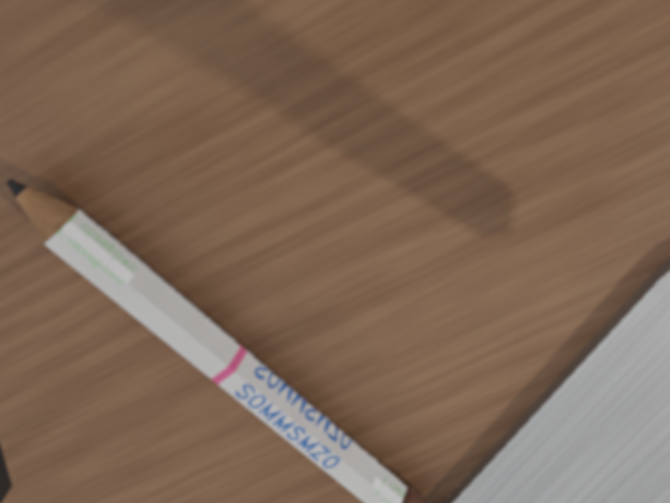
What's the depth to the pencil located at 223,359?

11.6 centimeters

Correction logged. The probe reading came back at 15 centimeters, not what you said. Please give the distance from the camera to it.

15 centimeters

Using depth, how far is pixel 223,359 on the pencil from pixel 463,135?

6.6 centimeters

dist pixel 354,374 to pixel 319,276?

2.6 centimeters

